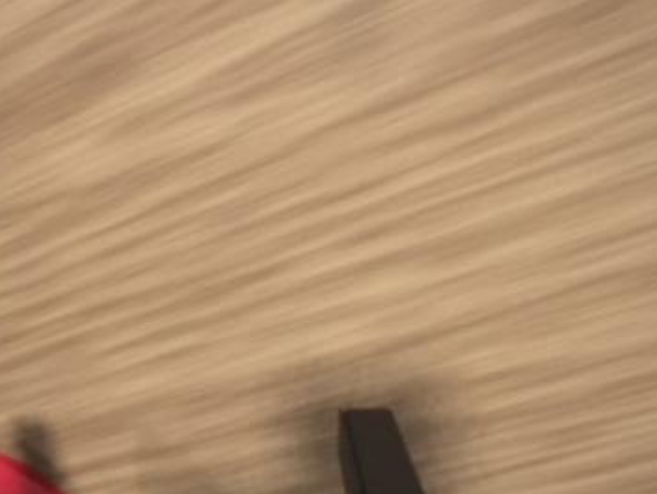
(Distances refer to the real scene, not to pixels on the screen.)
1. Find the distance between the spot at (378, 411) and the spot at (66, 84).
11.4 cm
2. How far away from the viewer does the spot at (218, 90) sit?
14 cm
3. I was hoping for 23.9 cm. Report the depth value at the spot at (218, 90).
14 cm
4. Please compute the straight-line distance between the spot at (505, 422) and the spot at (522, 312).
3.4 cm
